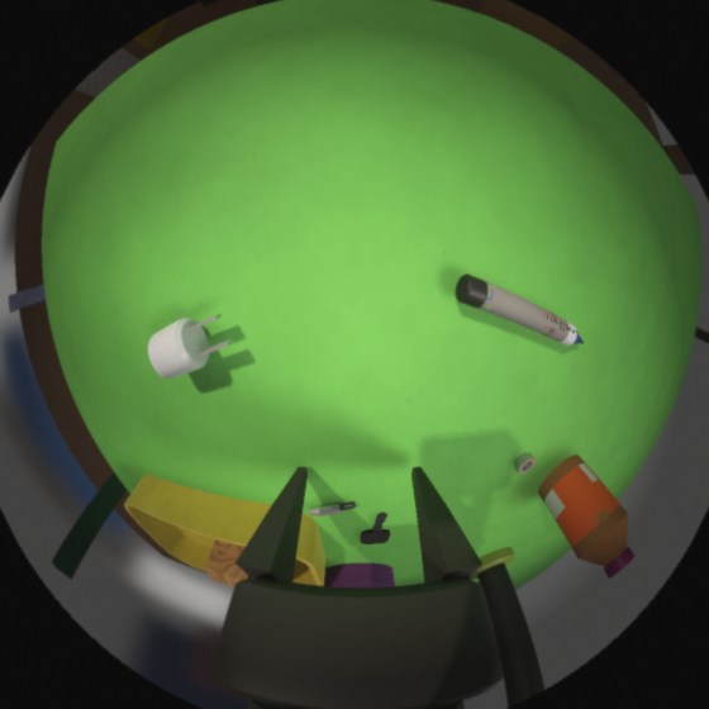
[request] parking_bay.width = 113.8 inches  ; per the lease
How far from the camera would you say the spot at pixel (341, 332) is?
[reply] The spot at pixel (341, 332) sits about 4.3 inches away.
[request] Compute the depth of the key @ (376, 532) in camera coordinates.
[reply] Looks like 6.6 inches.
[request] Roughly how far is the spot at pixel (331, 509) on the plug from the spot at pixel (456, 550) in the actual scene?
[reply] Roughly 4.1 inches in a straight line.
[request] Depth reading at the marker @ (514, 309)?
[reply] Roughly 3.6 inches from the viewpoint.
